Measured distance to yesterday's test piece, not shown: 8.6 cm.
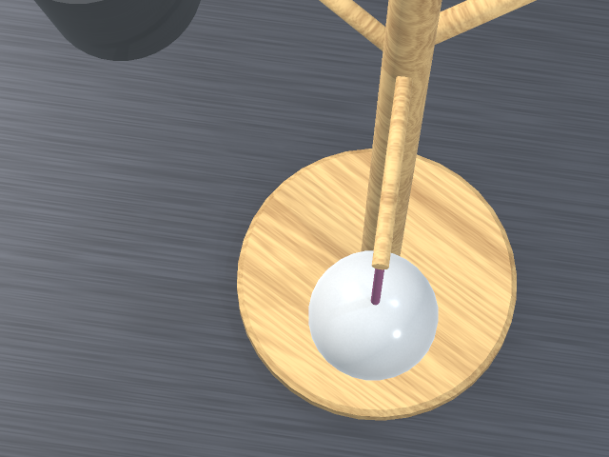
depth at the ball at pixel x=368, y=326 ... 99.3 cm
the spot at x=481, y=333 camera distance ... 123.5 cm
